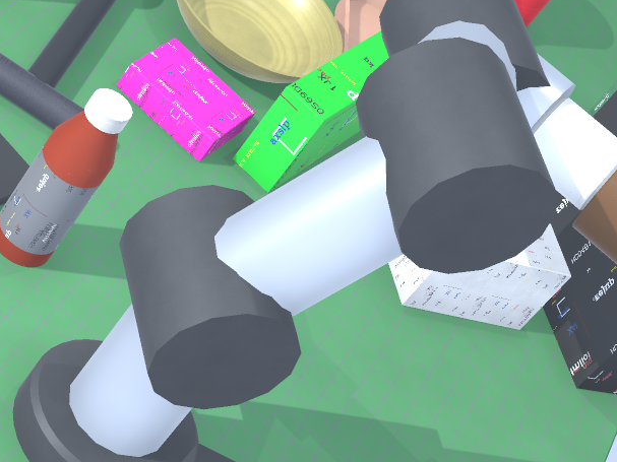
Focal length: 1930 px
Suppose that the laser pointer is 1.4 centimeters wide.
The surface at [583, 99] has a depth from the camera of 198.8 centimeters.
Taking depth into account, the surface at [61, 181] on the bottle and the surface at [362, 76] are 37.3 centimeters apart.
